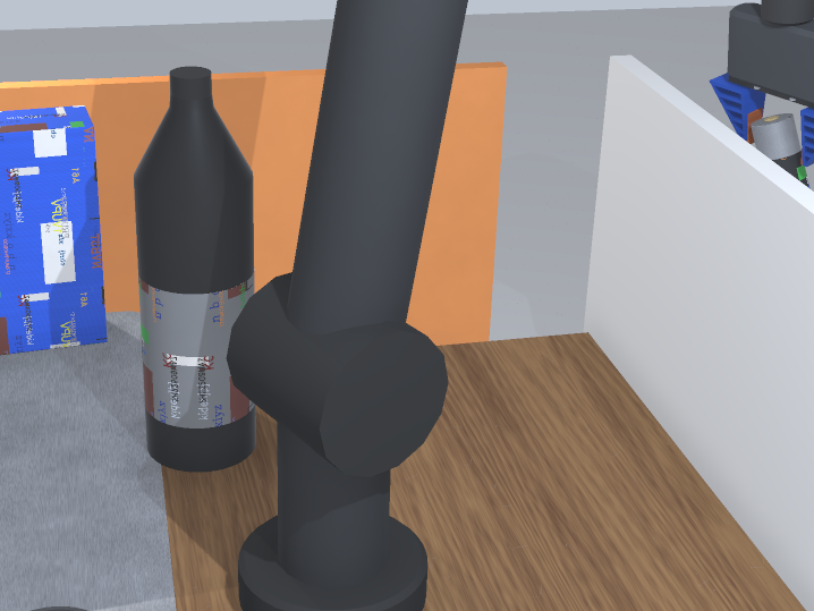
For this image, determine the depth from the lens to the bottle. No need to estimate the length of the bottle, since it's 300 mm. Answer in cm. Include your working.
Actual size ≈ 30.0 cm (your figure)
Edges: (188, 67), (204, 471)
Apparent size = √((204 - 188)² + (471 - 67)²) = 404 px
Focal length ≈ 1450 px
Depth = focal length × actual size / apparent size = 1450 × 30.0 / 404 = 107.7 cm
